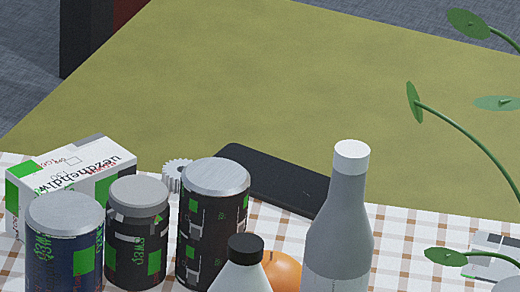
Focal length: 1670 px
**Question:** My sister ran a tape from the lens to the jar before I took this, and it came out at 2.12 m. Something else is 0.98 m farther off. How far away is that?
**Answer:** 3.1 m

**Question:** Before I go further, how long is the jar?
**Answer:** roughly 0.15 m

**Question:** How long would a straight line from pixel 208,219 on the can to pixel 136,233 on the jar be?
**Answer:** roughly 0.09 m

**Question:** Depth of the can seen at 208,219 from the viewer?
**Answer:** roughly 2.11 m

